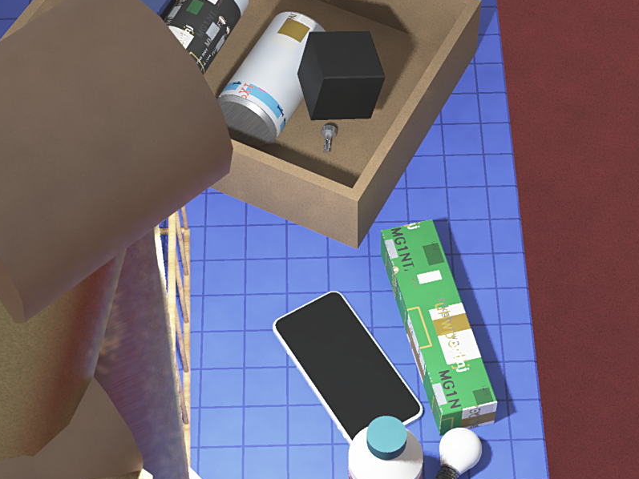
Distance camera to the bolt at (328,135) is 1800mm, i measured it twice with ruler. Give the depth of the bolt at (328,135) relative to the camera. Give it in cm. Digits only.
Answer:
180
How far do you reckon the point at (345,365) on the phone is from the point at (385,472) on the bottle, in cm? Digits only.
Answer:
21.5
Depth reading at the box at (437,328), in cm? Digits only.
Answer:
161.3
